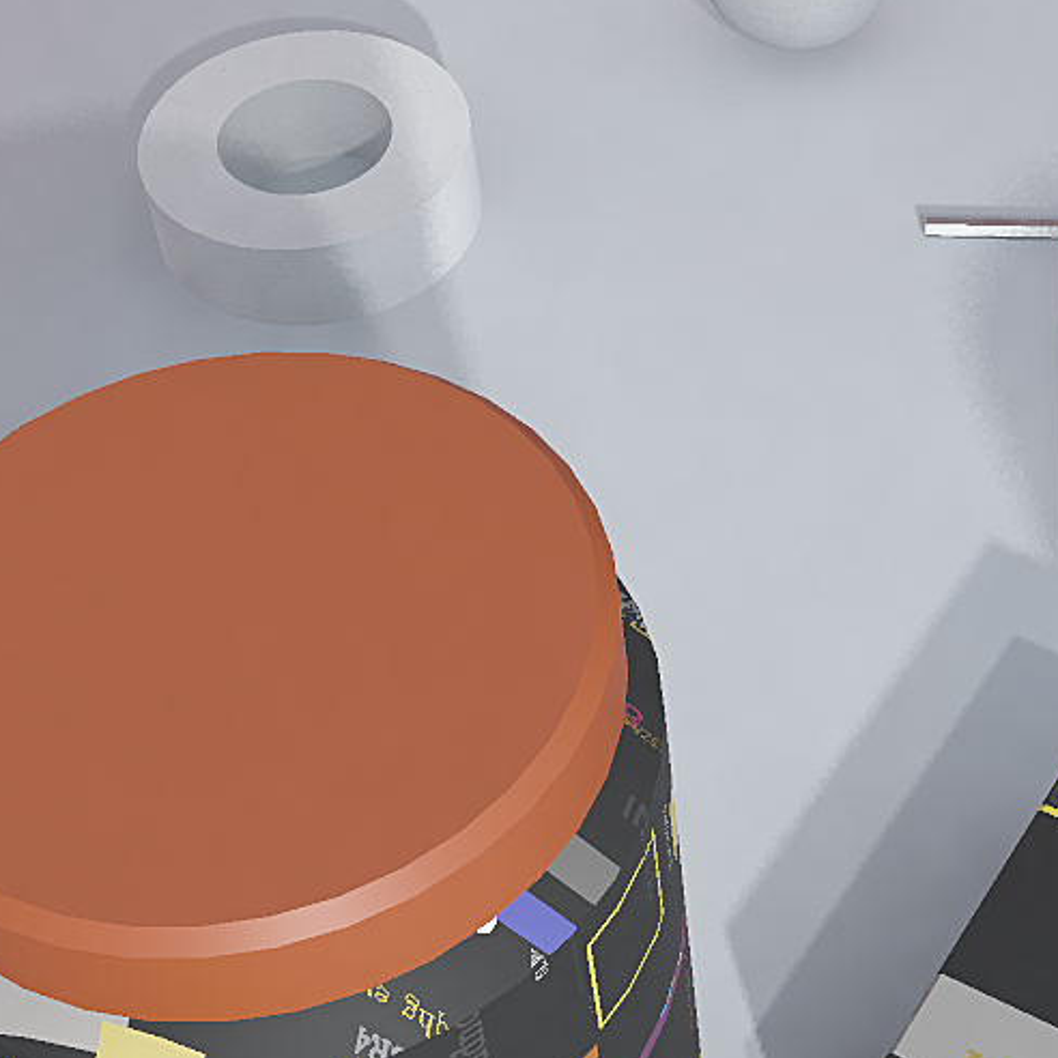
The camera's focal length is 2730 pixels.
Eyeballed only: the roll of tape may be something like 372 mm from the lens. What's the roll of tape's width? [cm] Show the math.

Distance ≈ 49.4 cm
Edges: (149, 205), (473, 151)
Span in the image = √((473 − 149)² + (205 − 151)²) = 328 px
Real span = distance × span in the image / focal length = 49.4 × 328 / 2730 = 5.9 cm
